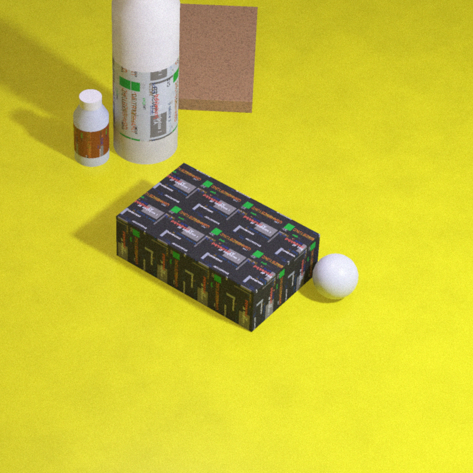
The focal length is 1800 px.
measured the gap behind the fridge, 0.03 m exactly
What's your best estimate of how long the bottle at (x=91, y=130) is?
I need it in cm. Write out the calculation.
Distance from the camera ≈ 240.4 cm
Opposite edges: (91, 89), (91, 166)
Span in pixels = 166 - 89 = 77 px
Actual span = distance from the camera × span in pixels / focal length = 240.4 × 77 / 1800 = 10.3 cm
